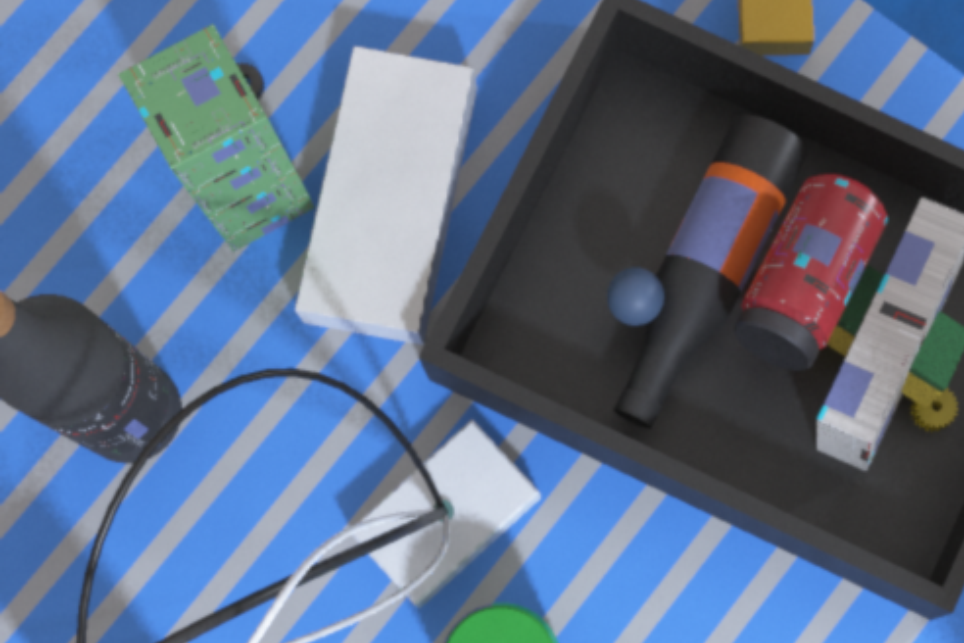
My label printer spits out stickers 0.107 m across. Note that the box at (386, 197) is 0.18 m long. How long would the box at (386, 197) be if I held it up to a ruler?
0.18 m

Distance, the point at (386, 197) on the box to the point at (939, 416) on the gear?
About 0.373 m

